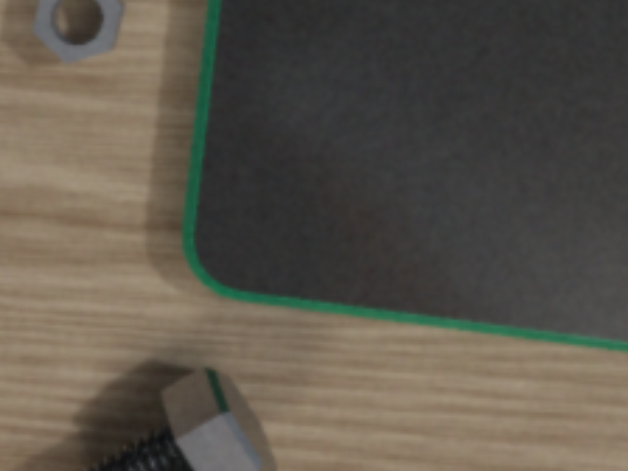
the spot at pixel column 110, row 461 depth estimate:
19.4 cm.
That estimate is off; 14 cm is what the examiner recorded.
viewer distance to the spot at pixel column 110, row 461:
14 cm.
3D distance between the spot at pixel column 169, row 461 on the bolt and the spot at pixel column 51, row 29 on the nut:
5.1 cm.
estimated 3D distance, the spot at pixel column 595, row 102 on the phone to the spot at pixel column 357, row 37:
2.6 cm.
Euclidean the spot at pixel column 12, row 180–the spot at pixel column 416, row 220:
4.7 cm.
